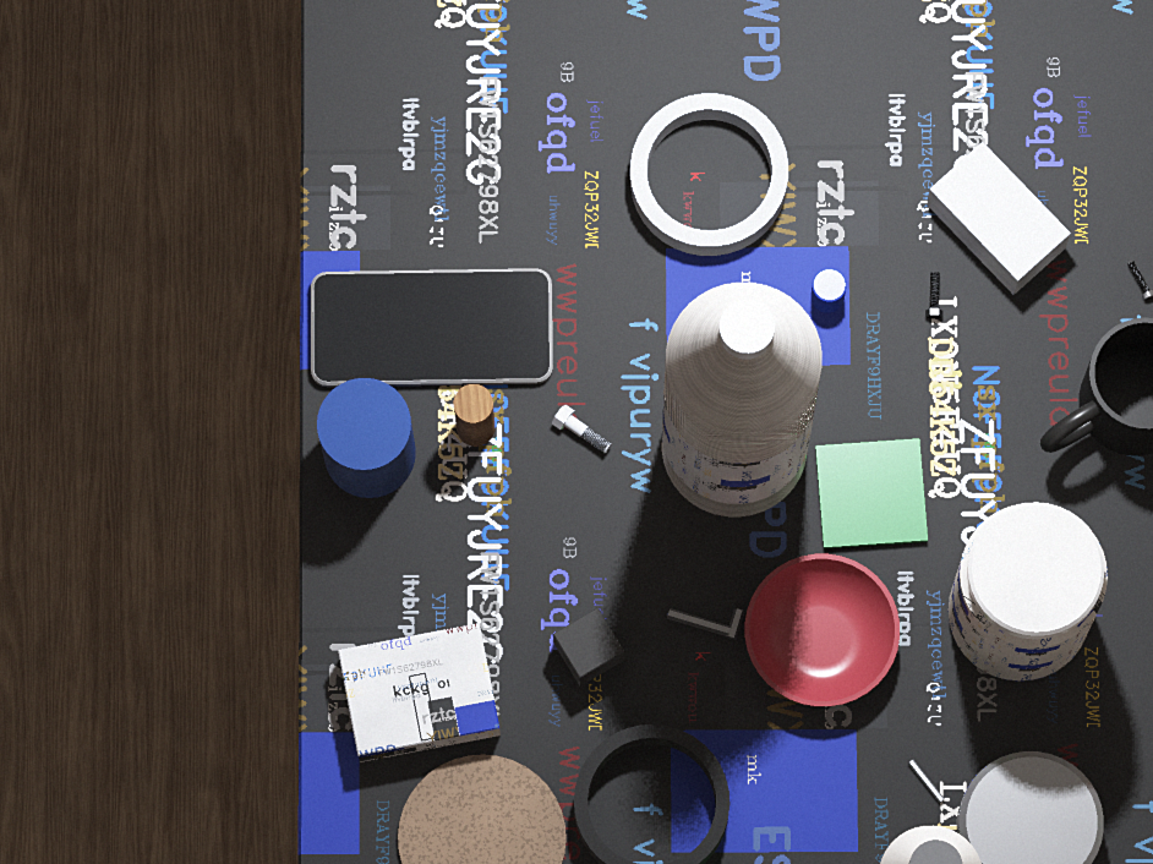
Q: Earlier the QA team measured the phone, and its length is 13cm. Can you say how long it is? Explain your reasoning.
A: Physical span = 13.0 cm (from the question)
So the length is 13.0 cm.
